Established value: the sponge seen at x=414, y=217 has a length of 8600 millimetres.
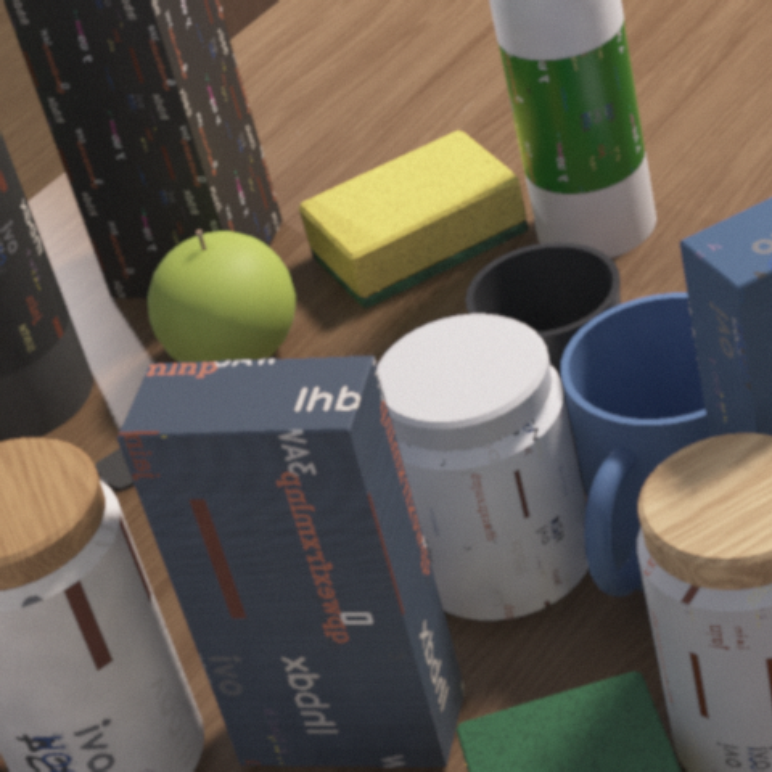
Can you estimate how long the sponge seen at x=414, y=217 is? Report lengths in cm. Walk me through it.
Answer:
8600 millimetres can't be right, so I'll go by the picture.
Depth ≈ 108.8 cm
Opposite edges: (319, 262), (511, 173)
Size in pixels = √((511 - 319)² + (262 - 173)²) = 212 px
Focal length ≈ 2180 px
Real size = depth · size in pixels / focal length = 108.8 · 212 / 2180 = 10.6 cm
